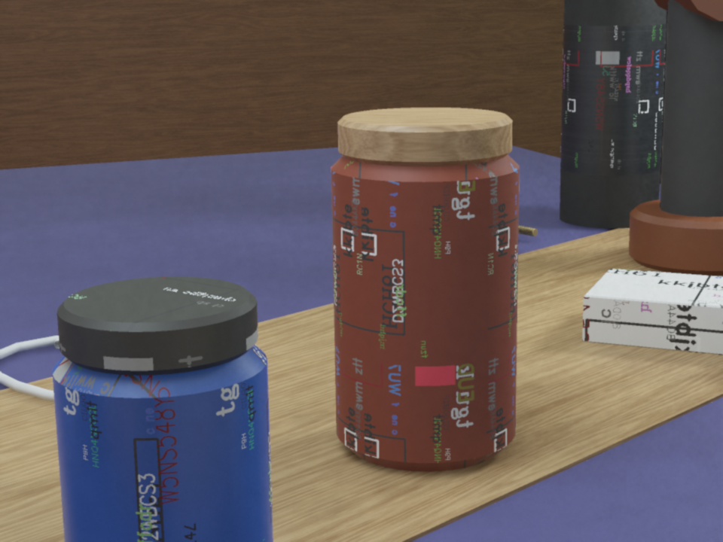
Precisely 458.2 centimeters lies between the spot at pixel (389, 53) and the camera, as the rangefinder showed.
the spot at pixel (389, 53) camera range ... 458.2 centimeters
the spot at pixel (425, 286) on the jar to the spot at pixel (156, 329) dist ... 15.7 centimeters
